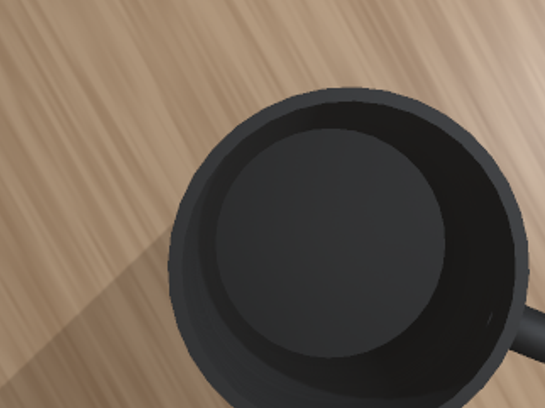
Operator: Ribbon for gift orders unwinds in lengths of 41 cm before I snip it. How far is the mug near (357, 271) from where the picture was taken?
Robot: 24.6 cm
